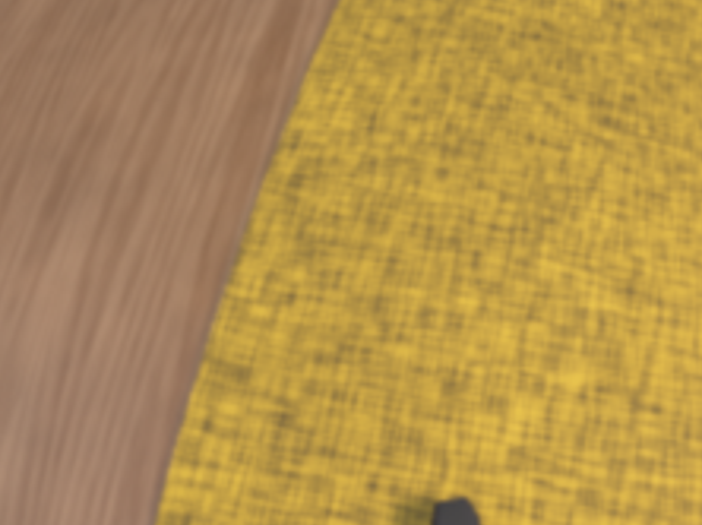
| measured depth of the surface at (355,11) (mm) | 336 |
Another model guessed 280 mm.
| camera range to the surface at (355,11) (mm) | 336 |
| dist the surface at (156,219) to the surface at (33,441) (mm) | 95 |
